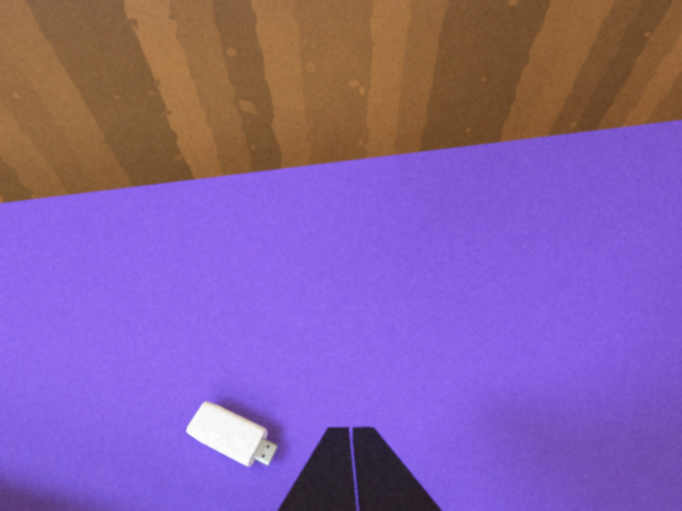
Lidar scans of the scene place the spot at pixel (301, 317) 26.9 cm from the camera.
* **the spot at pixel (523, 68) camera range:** 68.9 cm
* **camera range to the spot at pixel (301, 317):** 26.9 cm
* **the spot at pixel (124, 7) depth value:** 51.4 cm
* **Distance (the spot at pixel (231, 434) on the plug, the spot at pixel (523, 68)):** 75.6 cm
